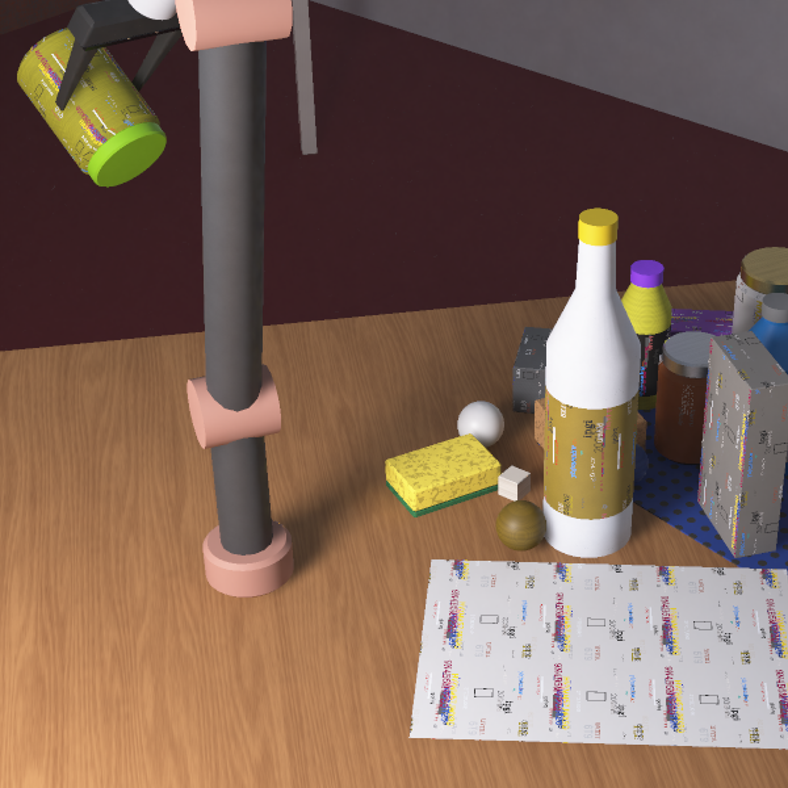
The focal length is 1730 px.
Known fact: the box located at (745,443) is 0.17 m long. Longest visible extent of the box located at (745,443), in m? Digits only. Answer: 0.17
